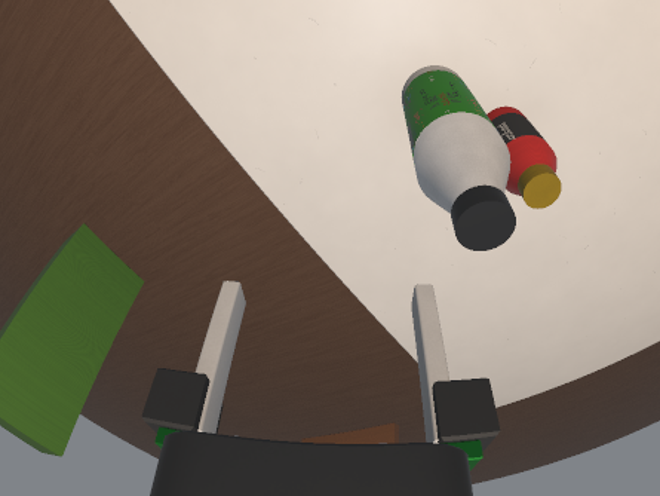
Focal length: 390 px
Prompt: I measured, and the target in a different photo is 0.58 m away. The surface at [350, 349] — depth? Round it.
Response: 1.91 m.

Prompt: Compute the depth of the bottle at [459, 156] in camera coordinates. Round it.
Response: 0.19 m.

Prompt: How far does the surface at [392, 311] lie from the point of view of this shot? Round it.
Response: 0.49 m.

